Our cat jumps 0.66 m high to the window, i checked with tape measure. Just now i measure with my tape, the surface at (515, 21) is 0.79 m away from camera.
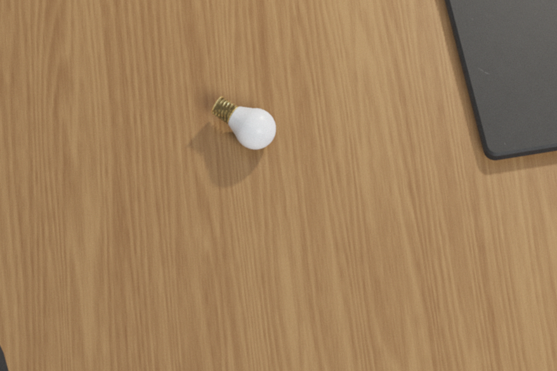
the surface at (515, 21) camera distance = 0.79 m
